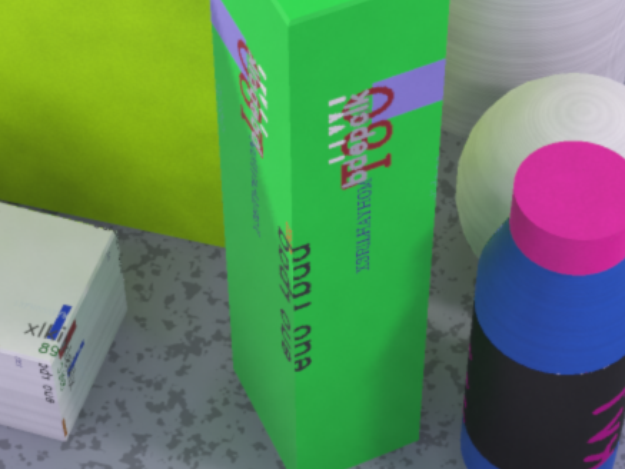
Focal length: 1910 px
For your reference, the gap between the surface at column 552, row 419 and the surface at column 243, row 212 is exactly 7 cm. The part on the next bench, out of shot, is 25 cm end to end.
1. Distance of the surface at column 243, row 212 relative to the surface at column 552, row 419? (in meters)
0.07
